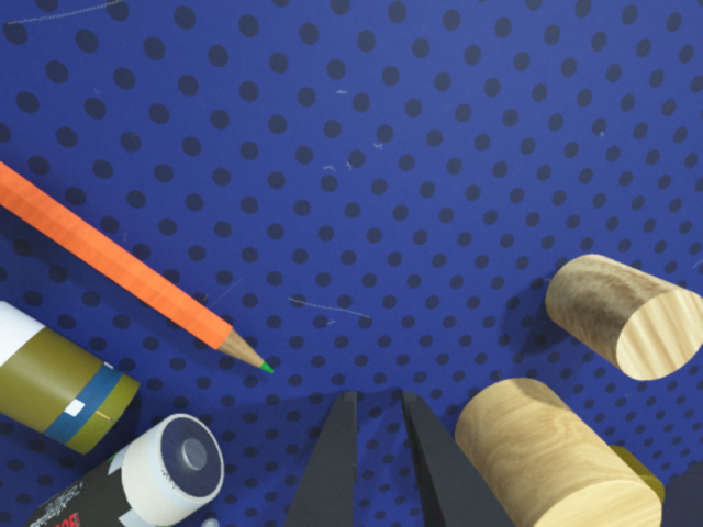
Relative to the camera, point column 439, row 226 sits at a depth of 5.6 inches.
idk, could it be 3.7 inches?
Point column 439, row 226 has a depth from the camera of 5.6 inches.
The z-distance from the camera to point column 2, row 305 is 4.6 inches.
